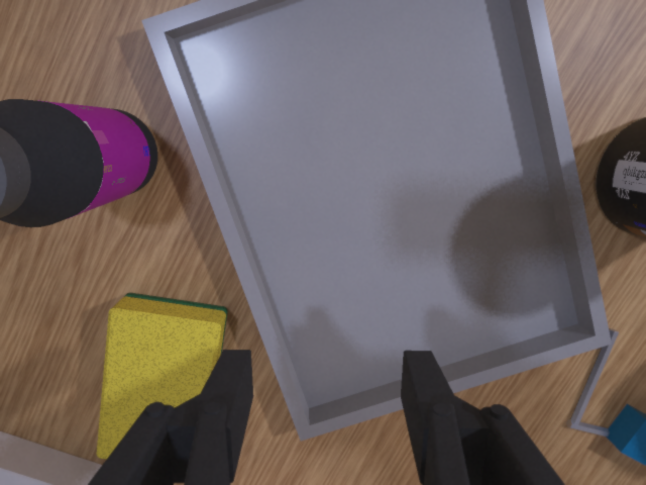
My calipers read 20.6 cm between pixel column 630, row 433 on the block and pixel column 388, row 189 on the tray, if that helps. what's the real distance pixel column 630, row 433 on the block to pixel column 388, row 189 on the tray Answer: Straight line: 20.6 cm.
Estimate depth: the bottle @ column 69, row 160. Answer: It's 16.8 cm away.
